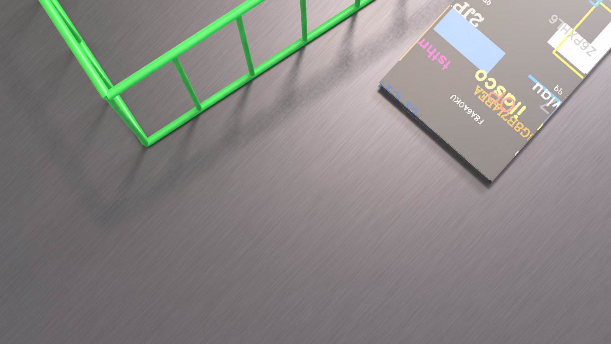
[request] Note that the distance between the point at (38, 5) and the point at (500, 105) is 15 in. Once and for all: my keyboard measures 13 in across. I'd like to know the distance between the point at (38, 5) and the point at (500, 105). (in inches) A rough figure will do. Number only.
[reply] 15
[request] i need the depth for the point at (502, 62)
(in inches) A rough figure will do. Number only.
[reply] 39
